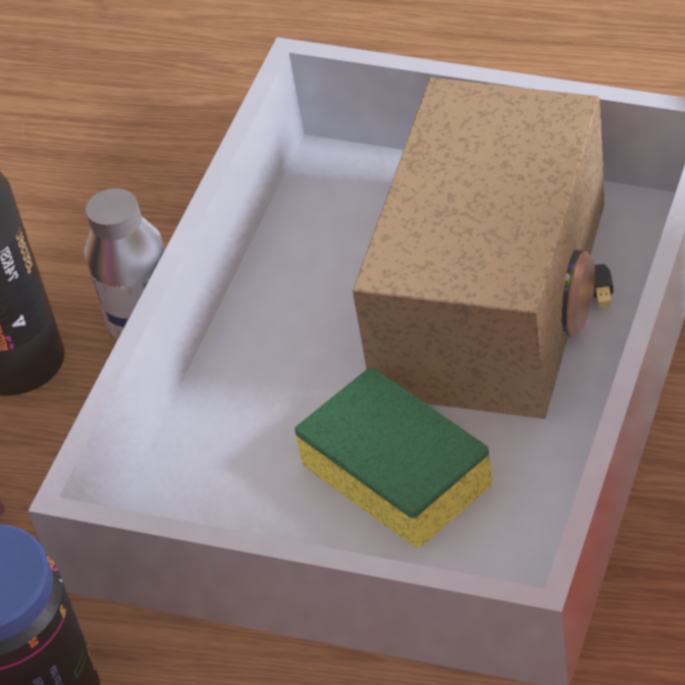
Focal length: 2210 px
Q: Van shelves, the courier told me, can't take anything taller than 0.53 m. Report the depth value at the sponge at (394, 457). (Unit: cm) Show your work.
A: Physical span ≈ 10.5 cm
Edge pixels: (323, 403), (465, 507)
Span in the image = √((465 - 323)² + (507 - 403)²) = 176 px
Depth = focal length · physical span / span in the image = 2210 · 10.5 / 176 = 131.8 cm
